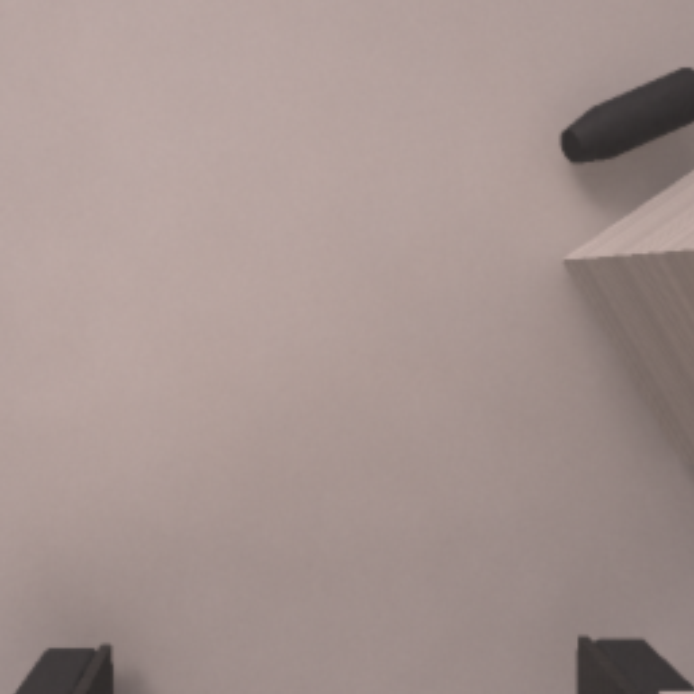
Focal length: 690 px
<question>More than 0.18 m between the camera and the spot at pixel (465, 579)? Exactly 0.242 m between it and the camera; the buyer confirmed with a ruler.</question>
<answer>yep</answer>
